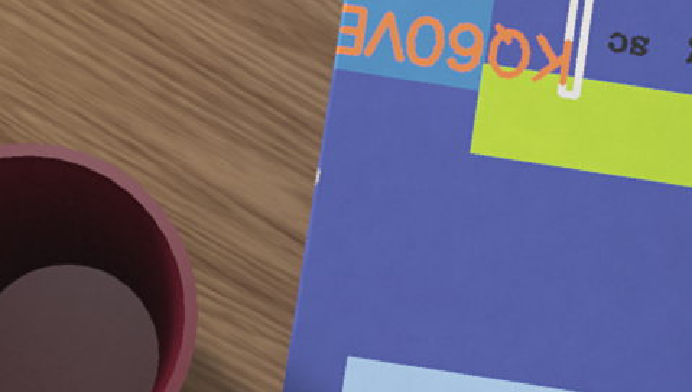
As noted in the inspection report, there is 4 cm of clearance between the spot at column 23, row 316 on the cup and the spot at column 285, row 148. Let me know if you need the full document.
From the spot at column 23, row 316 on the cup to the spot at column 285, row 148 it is 4 cm.
